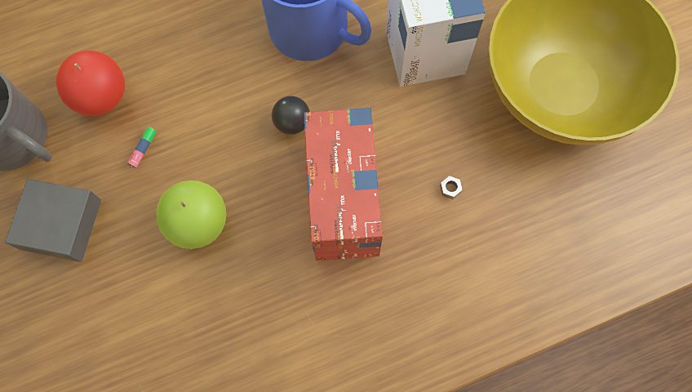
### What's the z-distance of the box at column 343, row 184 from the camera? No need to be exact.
0.62 m

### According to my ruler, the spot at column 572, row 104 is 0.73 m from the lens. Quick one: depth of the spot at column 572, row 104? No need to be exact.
0.73 m

